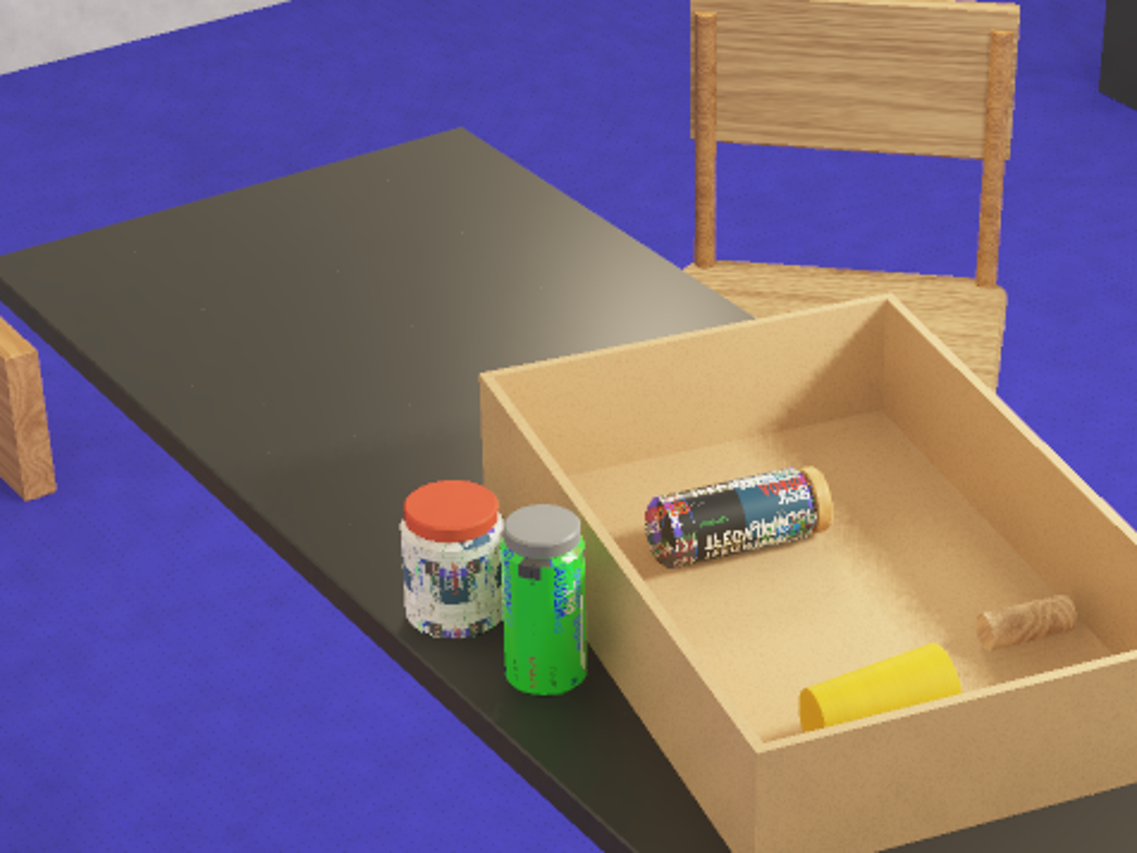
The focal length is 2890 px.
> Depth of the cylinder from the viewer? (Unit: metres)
2.37
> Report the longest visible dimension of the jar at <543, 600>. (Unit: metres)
0.16
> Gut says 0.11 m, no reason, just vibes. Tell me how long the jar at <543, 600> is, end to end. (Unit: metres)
0.16
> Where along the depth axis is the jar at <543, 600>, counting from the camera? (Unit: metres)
2.27
